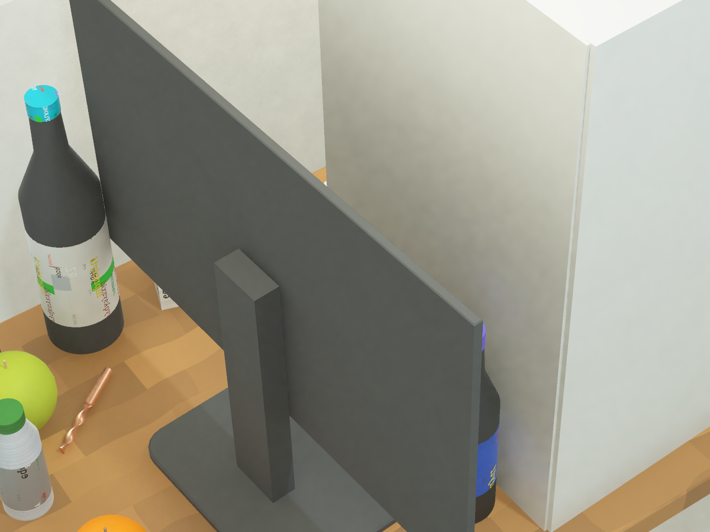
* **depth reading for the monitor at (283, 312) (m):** 1.5
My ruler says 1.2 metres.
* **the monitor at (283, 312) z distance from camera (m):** 1.2
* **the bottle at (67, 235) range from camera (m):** 1.3
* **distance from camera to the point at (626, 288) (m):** 1.2
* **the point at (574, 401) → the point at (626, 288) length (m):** 0.1
